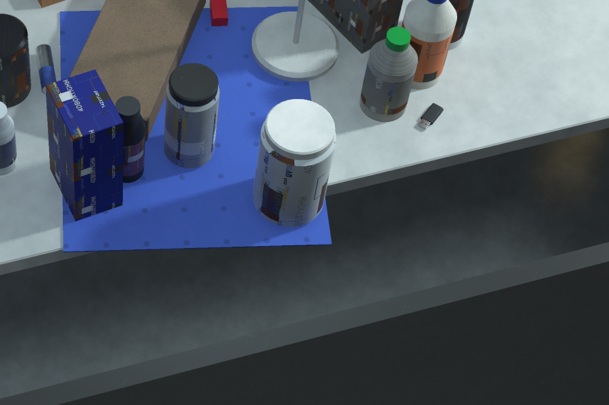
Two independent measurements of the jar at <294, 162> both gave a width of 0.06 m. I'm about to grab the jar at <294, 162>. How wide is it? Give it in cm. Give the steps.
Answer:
True size ≈ 6.0 cm (from the question)
There's nothing to calculate: the width is 6.0 cm.
